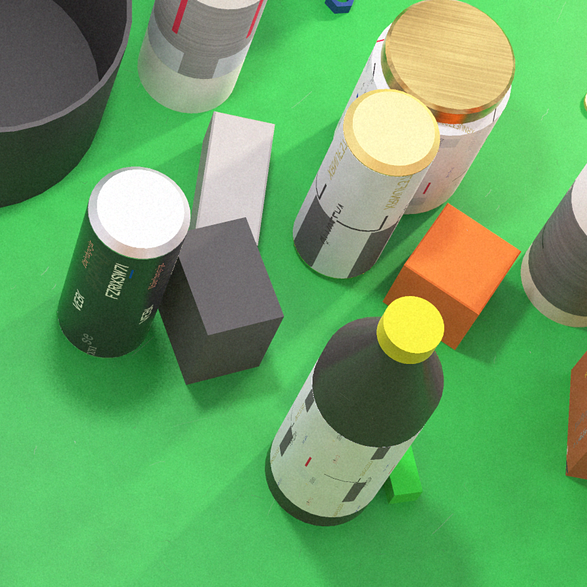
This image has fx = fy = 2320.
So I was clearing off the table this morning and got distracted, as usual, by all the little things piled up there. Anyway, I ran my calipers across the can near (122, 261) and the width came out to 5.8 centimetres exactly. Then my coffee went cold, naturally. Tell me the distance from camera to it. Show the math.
True size = 5.8 cm, as given
Edge pixels: (75, 246), (169, 278)
Size in pixels = sqrt((169 - 75)^2 + (278 - 246)^2) = 99 px
Depth = focal length * true size / size in pixels = 2320 * 5.8 / 99 = 135.9 cm
